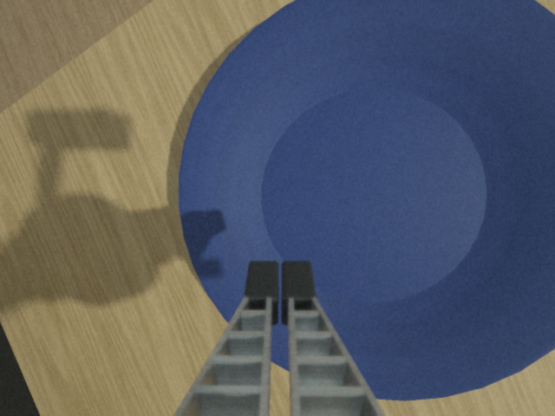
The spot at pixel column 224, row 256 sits 0.178 metres from the camera.
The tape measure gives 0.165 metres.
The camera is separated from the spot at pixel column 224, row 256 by 0.165 metres.
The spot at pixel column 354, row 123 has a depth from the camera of 0.15 metres.
